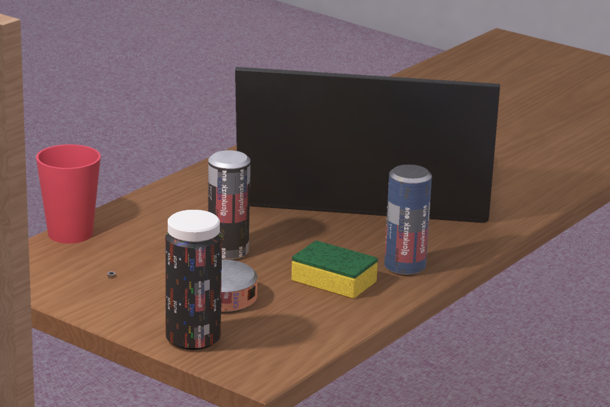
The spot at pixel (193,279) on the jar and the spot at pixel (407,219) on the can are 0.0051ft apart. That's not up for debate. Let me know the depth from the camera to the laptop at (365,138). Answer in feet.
7.6ft

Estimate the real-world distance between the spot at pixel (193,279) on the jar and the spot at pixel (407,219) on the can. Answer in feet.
That 0.0051ft doesn't fit this picture. I'd estimate 1.1ft.

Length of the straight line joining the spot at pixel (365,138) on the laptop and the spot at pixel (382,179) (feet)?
0.2ft

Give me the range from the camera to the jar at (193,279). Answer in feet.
6.6ft

